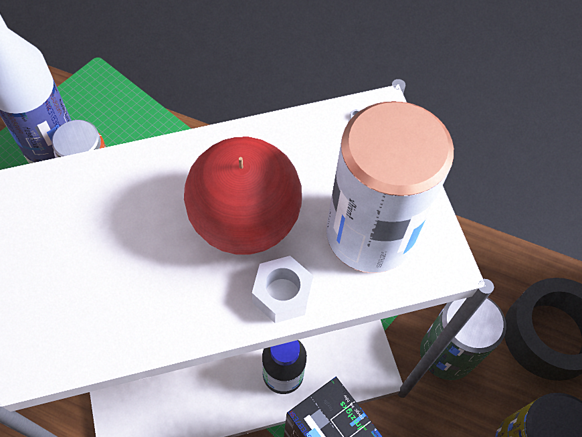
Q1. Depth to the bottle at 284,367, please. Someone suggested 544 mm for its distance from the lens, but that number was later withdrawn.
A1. 692 mm

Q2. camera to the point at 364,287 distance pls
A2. 486 mm

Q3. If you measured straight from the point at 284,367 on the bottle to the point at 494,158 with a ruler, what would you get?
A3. 1150 mm

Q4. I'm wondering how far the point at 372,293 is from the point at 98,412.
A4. 418 mm

